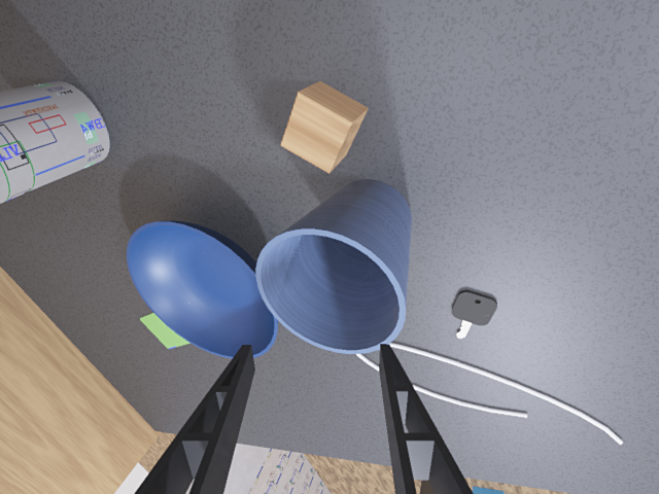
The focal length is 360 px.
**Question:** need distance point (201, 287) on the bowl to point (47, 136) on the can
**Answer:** 6.9 inches

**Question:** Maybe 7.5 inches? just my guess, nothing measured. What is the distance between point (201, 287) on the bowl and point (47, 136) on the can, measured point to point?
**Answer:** 6.9 inches

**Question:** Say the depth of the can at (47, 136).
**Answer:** 9.8 inches

